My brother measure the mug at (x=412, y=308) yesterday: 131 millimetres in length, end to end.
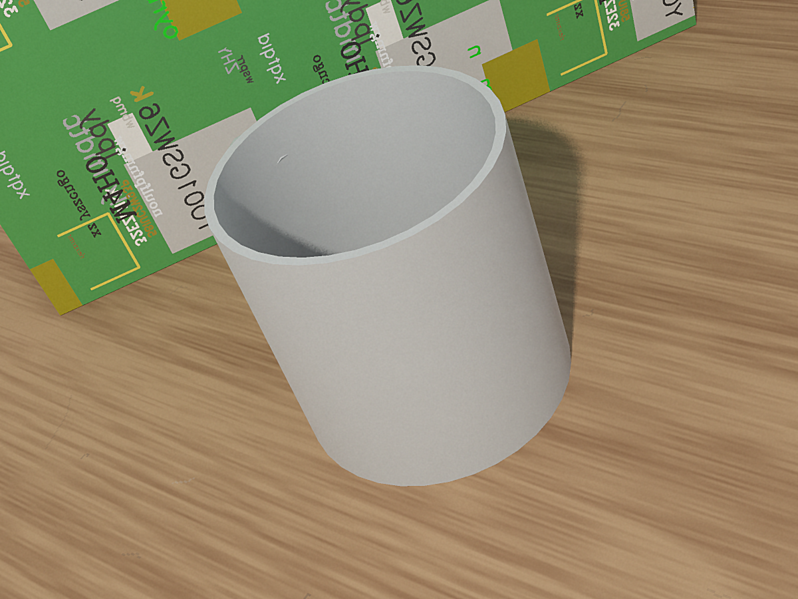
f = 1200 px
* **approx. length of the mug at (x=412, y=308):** 131 millimetres
